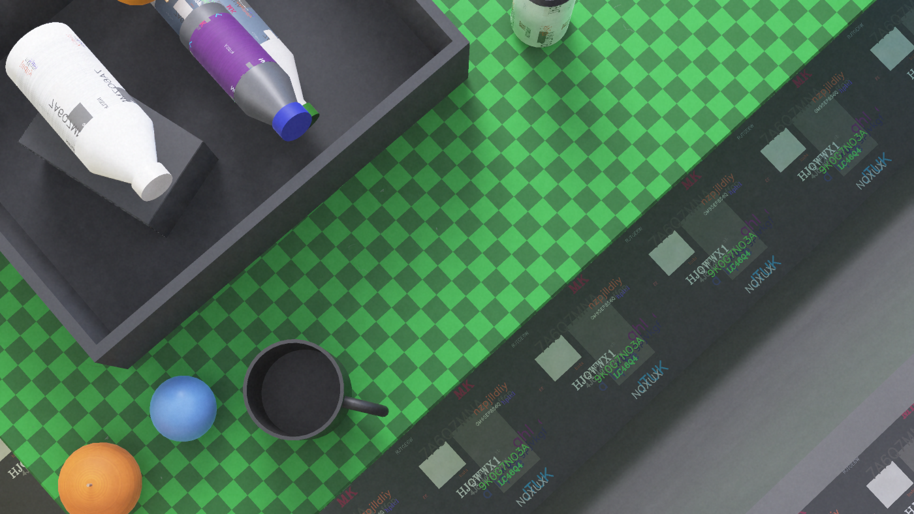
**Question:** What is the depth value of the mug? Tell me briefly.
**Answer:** Maybe 127.5 centimeters.

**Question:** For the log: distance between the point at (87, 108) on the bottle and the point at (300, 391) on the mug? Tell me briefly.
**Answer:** 31 centimeters or so.

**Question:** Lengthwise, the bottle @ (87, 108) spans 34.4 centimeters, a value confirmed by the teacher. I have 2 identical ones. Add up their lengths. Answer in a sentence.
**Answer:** Going by the figure you gave, it's 68.8 centimeters.

